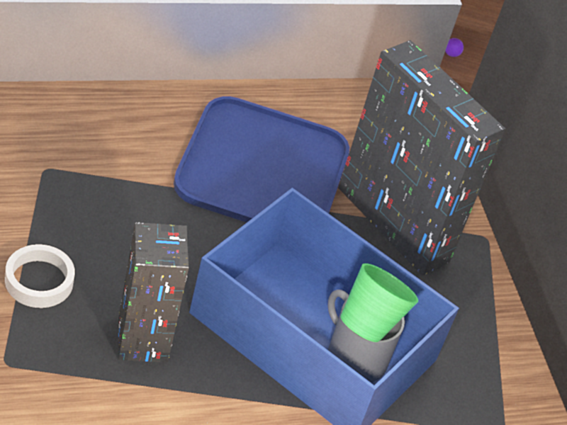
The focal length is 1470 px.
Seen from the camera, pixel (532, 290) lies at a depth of 2.4 metres.
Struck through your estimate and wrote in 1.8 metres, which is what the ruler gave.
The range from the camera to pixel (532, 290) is 1.8 metres.
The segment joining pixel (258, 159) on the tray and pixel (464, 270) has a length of 0.3 metres.
